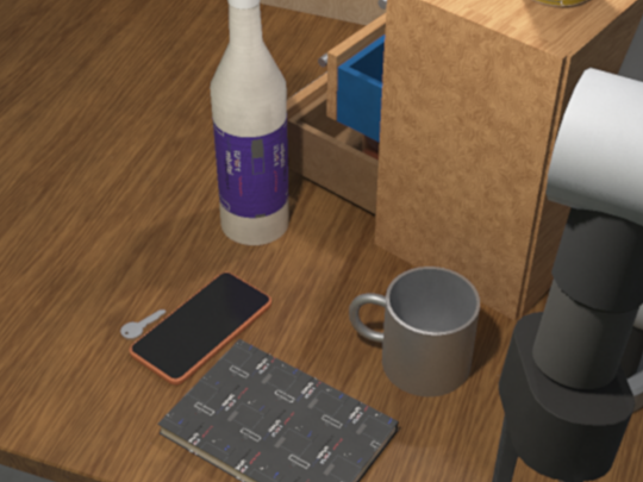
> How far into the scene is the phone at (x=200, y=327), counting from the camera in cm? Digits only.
111.5
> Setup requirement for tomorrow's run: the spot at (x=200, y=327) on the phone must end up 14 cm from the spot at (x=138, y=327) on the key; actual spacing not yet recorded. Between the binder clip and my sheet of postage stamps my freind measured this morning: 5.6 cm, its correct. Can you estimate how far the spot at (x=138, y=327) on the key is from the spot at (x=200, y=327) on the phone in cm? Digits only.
6.3
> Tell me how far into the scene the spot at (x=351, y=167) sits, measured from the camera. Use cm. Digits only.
121.1
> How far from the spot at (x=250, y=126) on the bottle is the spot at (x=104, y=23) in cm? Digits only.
52.6
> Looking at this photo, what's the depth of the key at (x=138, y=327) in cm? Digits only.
112.1
